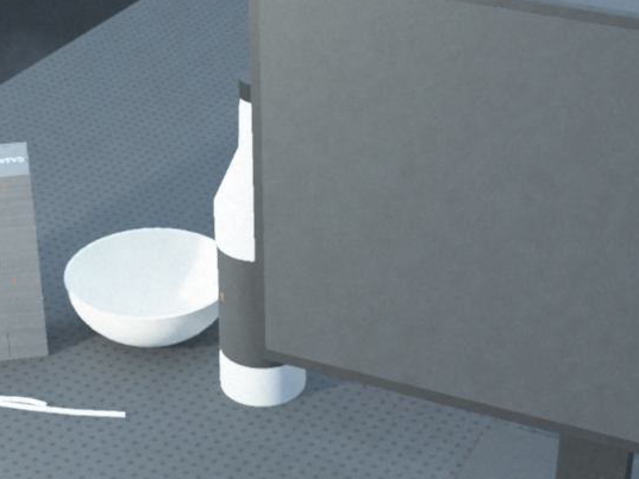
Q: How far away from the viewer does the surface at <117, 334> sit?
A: Estimated at 153 centimeters.
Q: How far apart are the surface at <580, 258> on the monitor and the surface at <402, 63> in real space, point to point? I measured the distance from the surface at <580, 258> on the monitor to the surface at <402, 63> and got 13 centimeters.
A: The stated value is 13 centimeters.
